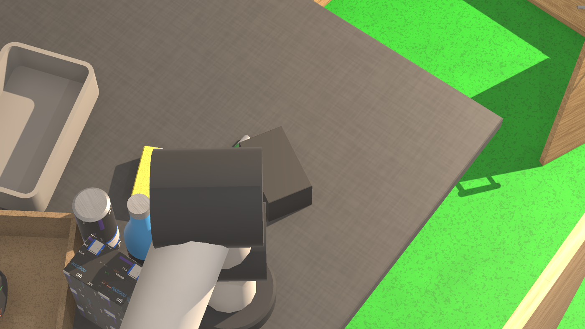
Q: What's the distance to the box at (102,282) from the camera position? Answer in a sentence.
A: The box at (102,282) has a depth from the camera of 1.67 m.
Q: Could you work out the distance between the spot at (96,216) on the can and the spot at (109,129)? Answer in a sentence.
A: The vector from the spot at (96,216) on the can to the spot at (109,129) has a length of 0.25 m.
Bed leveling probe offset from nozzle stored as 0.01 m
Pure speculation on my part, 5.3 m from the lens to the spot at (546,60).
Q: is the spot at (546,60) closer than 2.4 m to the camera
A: nope
